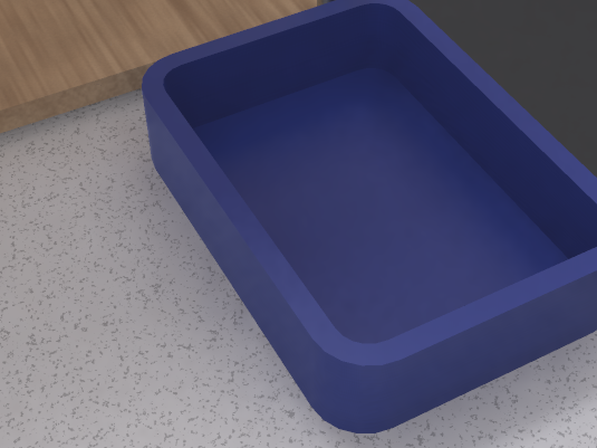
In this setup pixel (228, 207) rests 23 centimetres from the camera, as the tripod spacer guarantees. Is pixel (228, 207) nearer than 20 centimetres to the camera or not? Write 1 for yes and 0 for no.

0

